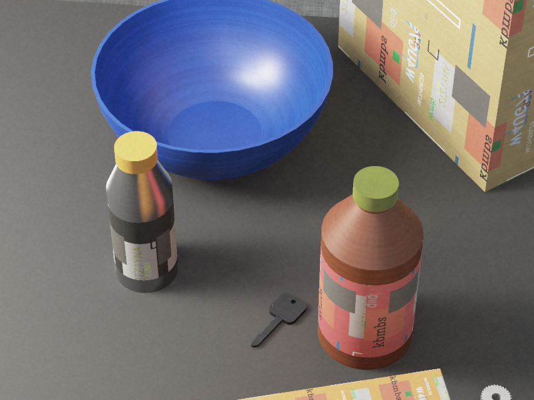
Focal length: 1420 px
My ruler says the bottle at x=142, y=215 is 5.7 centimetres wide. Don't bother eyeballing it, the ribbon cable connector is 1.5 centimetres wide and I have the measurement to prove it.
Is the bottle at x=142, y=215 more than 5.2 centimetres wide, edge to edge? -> Yes
